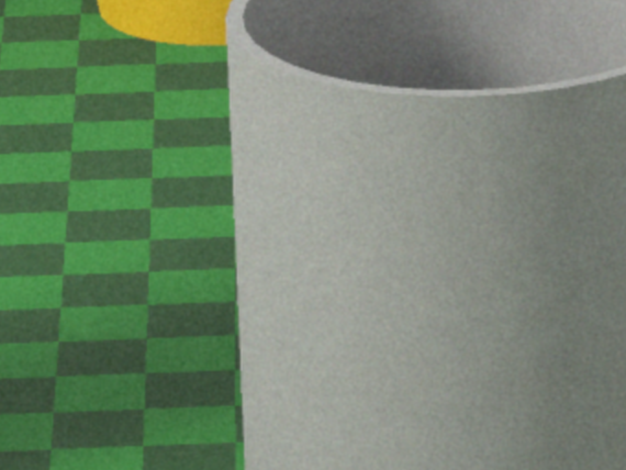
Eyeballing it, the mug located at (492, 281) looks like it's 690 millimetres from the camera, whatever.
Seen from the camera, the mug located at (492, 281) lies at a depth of 1049 millimetres.
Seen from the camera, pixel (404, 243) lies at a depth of 1048 millimetres.
